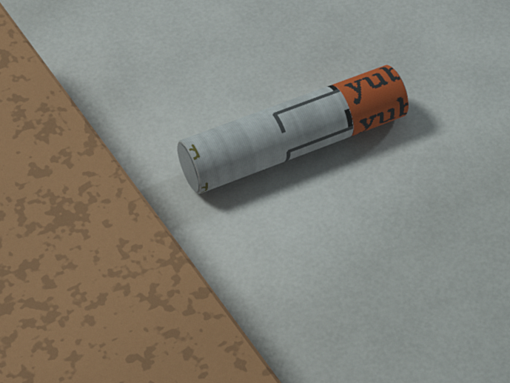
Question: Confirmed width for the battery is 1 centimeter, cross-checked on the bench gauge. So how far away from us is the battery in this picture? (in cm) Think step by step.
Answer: True size = 1.0 cm (your figure)
Endpoints: (284, 102), (303, 154)
Apparent size = sqrt((303 - 284)^2 + (154 - 102)^2) = 55 px
Focal length ≈ 1600 px
Distance = focal length * true size / apparent size = 1600 * 1.0 / 55 = 29.1 cm
